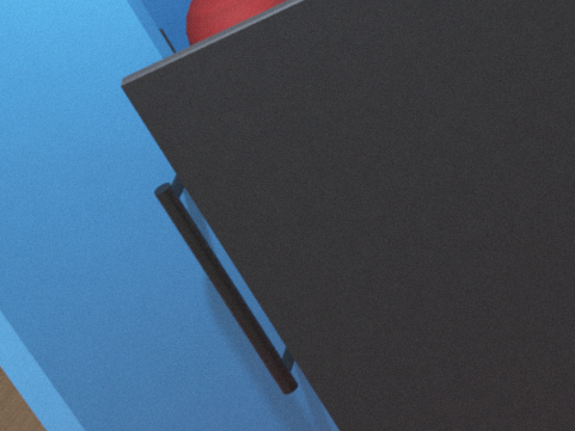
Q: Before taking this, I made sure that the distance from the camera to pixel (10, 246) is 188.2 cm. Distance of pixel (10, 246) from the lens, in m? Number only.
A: 1.882
